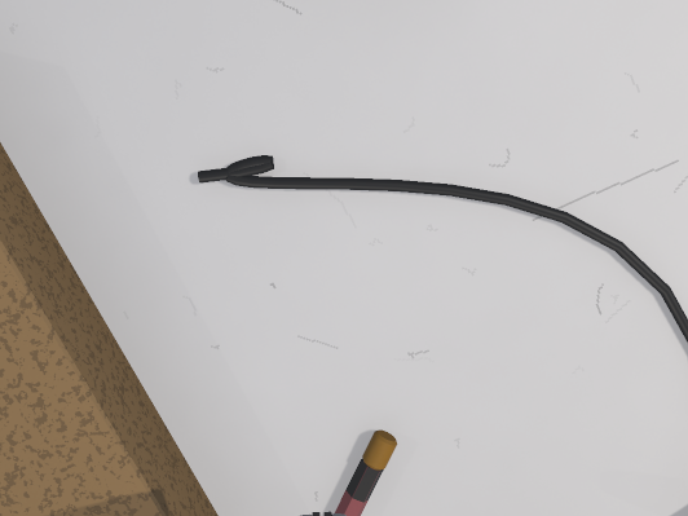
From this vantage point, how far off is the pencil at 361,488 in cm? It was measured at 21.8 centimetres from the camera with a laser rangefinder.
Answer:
21.8 centimetres
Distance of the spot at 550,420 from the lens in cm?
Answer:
22.6 centimetres
